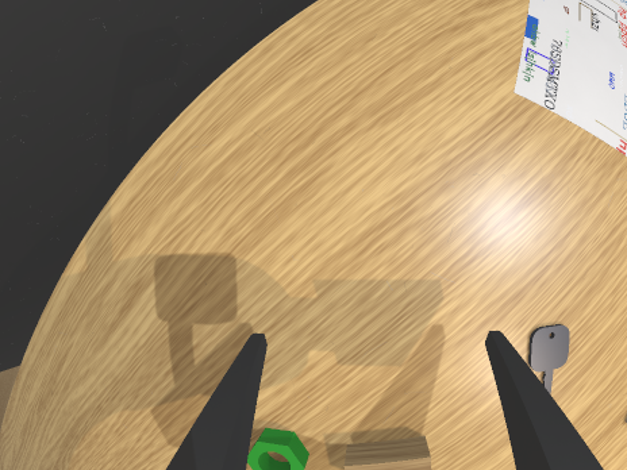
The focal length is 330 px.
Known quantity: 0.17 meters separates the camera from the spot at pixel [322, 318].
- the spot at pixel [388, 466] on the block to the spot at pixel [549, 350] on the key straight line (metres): 0.11
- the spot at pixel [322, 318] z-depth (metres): 0.17
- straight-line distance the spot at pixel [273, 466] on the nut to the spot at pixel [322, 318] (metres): 0.1
